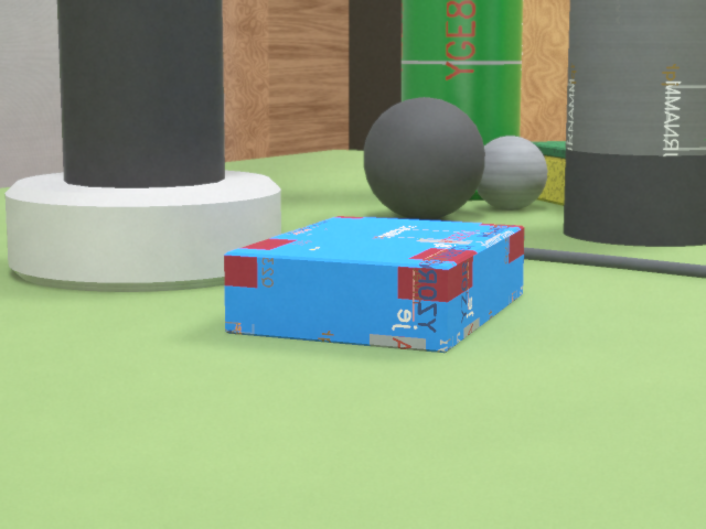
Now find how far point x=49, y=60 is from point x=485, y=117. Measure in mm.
464 millimetres

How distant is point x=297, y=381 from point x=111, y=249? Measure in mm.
139 millimetres

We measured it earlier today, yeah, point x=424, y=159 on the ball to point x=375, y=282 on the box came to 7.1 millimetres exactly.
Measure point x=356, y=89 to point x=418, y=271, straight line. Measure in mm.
4058 millimetres

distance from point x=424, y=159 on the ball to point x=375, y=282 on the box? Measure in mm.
7.1 millimetres can't be right. It looks like about 251 millimetres.

